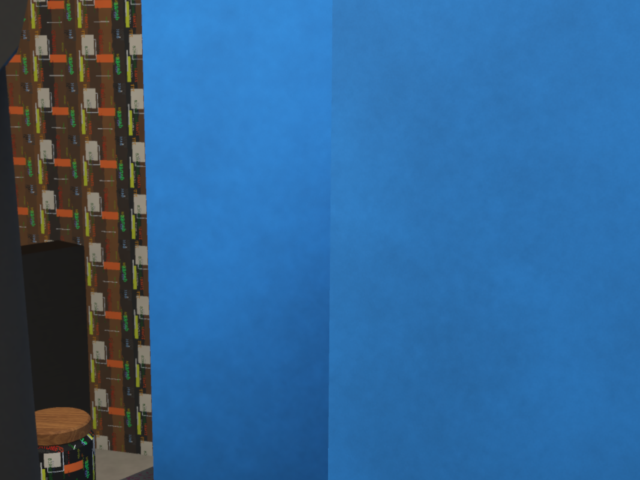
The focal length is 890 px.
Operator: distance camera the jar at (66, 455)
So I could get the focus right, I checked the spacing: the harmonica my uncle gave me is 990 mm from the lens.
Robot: ~867 mm
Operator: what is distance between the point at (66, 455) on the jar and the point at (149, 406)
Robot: ~2577 mm
